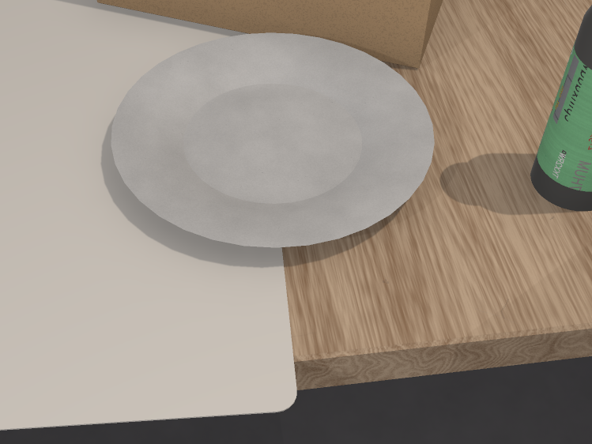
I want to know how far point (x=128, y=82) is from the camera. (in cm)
47.9 cm.
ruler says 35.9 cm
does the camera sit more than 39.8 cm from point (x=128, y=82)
No
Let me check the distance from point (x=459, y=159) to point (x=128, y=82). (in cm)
I get 15.3 cm.
